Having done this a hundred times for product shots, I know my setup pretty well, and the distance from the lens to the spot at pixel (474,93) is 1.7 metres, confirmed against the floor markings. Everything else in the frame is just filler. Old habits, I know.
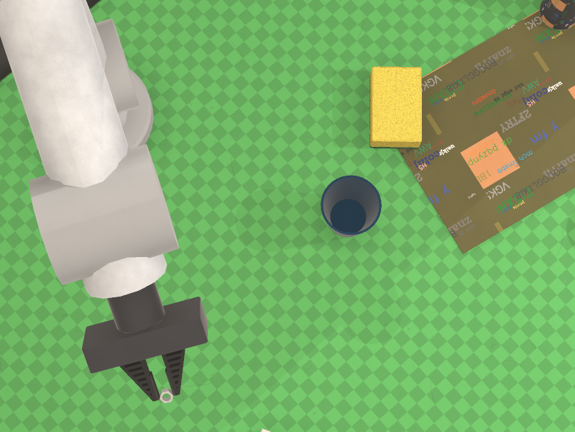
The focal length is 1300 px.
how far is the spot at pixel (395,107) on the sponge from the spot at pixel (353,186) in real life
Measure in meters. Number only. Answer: 0.12
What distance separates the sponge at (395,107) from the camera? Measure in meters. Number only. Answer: 1.66
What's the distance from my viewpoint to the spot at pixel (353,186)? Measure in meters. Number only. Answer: 1.63
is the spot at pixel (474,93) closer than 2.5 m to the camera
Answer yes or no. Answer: Yes.
